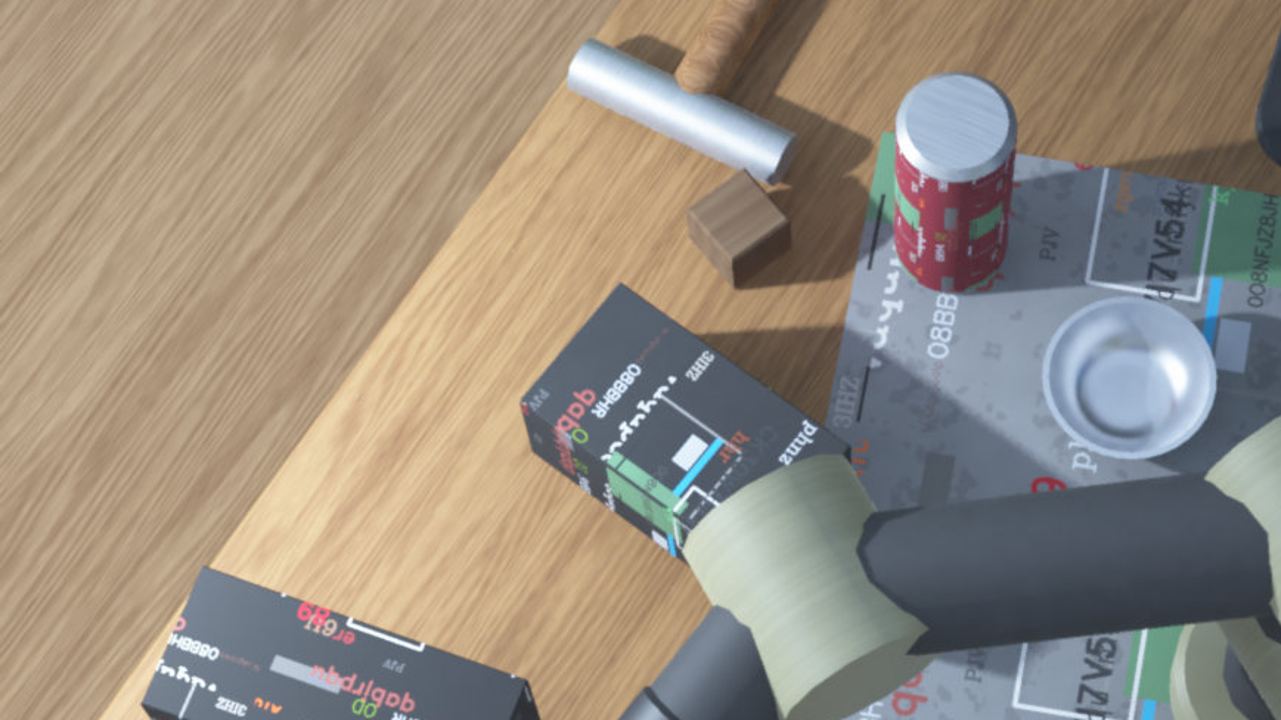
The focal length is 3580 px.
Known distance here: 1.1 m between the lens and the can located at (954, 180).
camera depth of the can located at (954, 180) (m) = 1.1
